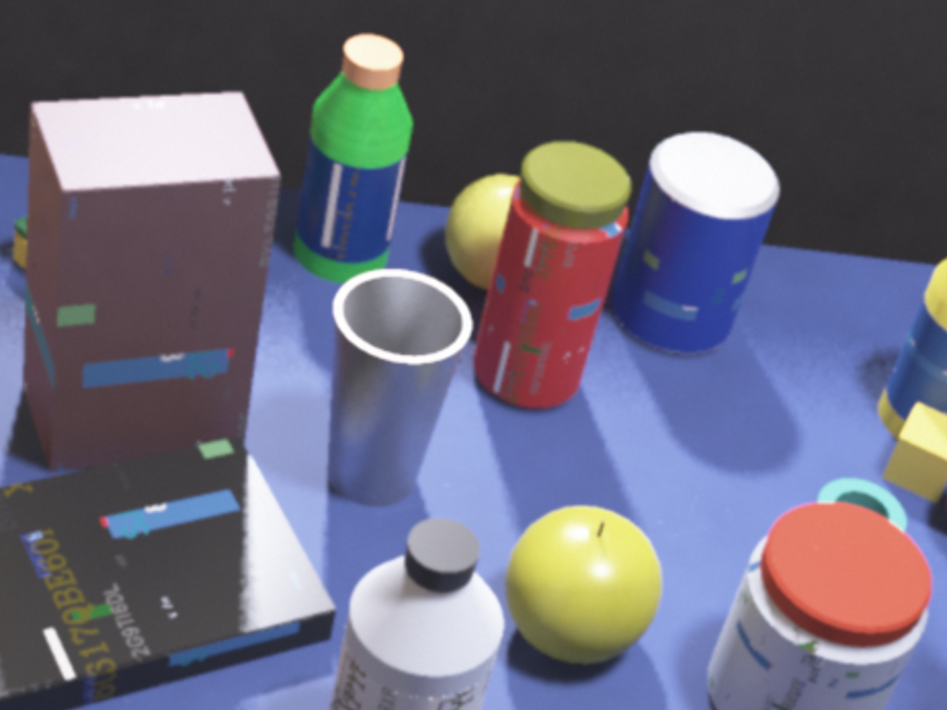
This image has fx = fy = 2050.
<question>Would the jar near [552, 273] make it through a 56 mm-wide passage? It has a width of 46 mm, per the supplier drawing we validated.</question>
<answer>Yep.</answer>
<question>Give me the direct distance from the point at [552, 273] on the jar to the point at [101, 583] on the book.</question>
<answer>217 mm.</answer>
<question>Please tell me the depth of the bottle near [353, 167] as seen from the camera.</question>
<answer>870 mm.</answer>
